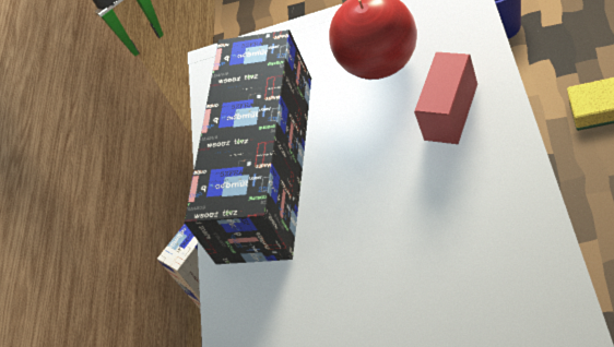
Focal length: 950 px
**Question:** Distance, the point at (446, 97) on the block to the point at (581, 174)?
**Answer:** 57.4 cm.

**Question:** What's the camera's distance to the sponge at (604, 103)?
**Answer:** 132.1 cm.

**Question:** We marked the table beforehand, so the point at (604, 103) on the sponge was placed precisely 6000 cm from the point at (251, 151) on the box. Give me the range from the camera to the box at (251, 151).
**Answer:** 79.1 cm.

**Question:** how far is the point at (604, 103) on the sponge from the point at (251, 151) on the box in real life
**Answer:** That 6000 cm doesn't fit this picture. I'd estimate 70.1 cm.

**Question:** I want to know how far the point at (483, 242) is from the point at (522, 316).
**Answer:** 7.1 cm.

